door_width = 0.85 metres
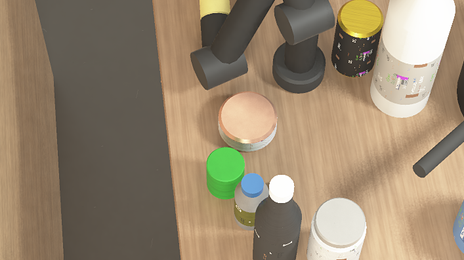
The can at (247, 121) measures 0.08 metres across.
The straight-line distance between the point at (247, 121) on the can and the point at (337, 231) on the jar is 0.25 metres.
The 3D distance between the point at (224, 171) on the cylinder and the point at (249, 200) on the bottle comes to 0.07 metres.
